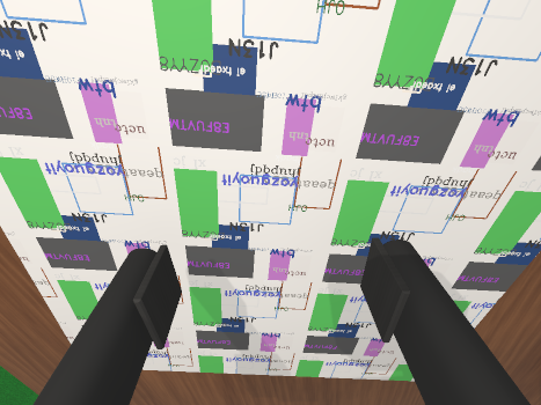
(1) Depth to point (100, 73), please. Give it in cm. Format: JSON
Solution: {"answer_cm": 6.5}
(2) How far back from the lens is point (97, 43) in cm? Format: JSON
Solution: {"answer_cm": 6.2}
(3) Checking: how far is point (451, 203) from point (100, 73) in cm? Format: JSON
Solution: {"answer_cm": 11.8}
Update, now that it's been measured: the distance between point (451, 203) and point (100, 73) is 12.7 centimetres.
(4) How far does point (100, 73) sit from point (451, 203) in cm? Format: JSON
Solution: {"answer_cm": 12.7}
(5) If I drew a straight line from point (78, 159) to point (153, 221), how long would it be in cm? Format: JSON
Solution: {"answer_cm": 3.4}
